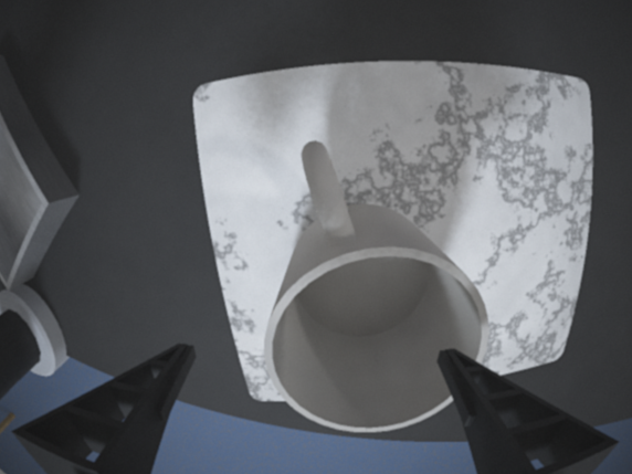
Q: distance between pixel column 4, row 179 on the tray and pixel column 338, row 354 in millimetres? Somewhere around 292 millimetres.
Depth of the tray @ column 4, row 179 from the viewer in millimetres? 172 millimetres or so.
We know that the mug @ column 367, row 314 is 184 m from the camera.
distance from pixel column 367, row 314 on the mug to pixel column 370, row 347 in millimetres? My estimate is 20 millimetres.
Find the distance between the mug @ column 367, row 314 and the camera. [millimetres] About 184 millimetres, going by the photo. Is 184 m a typo?
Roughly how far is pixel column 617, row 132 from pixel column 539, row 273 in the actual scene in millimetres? The distance is about 122 millimetres.
